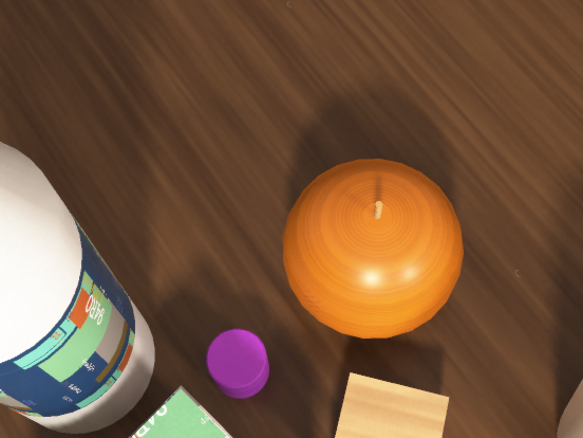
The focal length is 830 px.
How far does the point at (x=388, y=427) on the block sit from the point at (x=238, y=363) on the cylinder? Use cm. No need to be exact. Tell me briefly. 6 cm
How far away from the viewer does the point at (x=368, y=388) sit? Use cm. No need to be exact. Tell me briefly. Maybe 31 cm.
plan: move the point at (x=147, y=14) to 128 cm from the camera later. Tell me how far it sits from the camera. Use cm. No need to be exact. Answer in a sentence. The depth is 41 cm.
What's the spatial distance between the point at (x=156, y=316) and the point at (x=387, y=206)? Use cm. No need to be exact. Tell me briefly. Approximately 12 cm.
